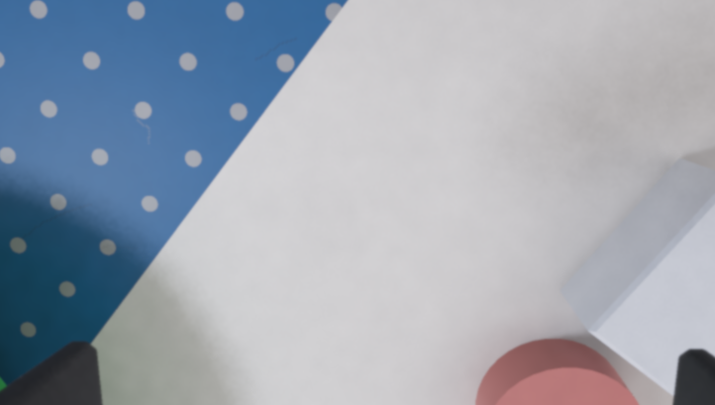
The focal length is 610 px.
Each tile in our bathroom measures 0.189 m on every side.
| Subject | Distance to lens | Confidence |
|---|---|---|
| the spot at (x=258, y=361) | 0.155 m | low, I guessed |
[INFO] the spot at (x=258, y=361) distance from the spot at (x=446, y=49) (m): 0.124
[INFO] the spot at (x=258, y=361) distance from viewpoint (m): 0.215
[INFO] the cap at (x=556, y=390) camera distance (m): 0.188
